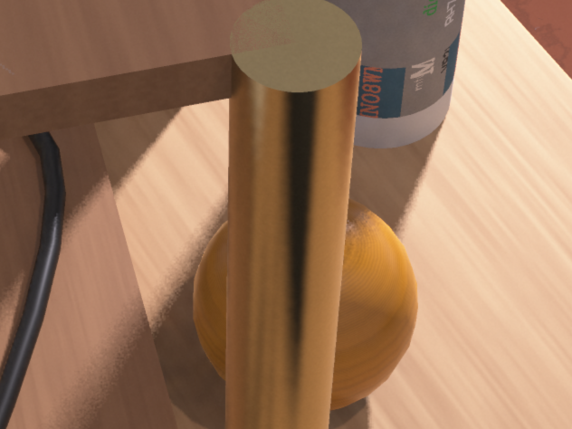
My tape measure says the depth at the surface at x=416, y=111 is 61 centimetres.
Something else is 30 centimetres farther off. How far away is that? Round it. 91 centimetres
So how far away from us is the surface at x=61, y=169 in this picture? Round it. 59 centimetres
